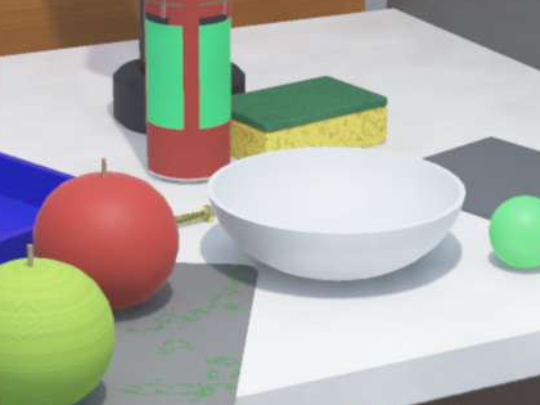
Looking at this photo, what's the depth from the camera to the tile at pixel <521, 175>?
1125 mm
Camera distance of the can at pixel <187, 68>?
1094 mm
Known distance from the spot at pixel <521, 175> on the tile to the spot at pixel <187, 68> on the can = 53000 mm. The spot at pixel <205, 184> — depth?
1124 mm
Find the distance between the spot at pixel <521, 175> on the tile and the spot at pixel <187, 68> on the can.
About 219 mm, going by the photo. Is 53000 mm a typo?
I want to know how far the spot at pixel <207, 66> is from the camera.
1097 mm
